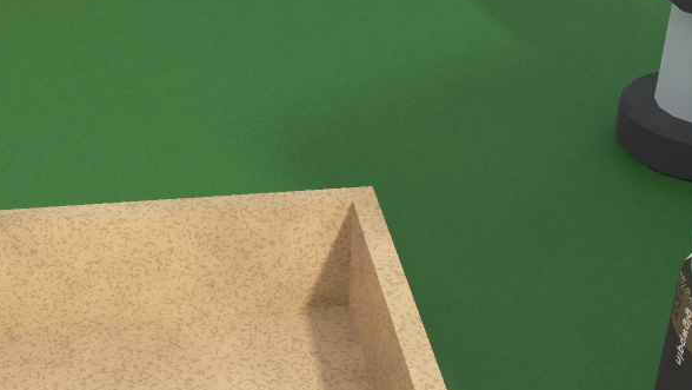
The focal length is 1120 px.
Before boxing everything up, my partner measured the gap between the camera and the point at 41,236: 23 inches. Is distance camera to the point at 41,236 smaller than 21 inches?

no

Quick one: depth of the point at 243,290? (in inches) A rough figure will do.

25 inches

